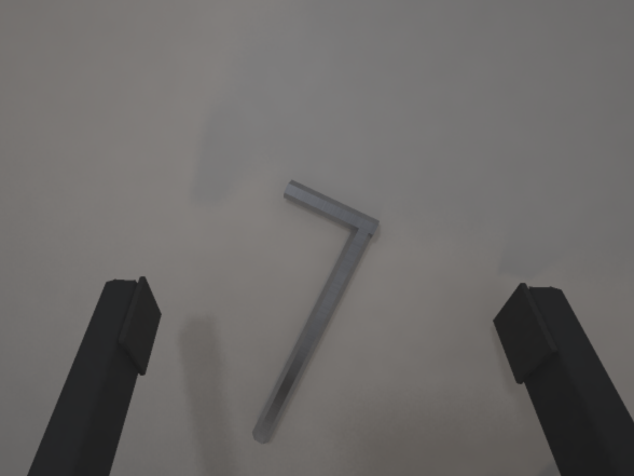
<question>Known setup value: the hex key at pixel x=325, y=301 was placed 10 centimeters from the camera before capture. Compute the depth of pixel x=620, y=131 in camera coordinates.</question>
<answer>9.8 centimeters</answer>
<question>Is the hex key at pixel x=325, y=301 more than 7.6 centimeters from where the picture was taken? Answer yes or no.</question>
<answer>yes</answer>
